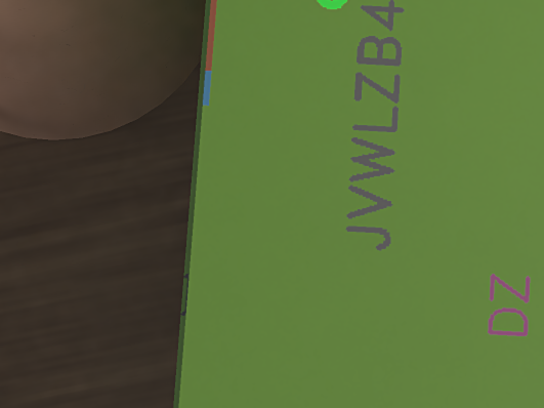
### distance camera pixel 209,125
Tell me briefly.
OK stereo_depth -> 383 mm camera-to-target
In camera coordinates, pixel 209,125 has a depth of 383 mm.

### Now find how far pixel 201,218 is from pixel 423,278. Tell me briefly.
Pixel 423,278 and pixel 201,218 are 36 mm apart.

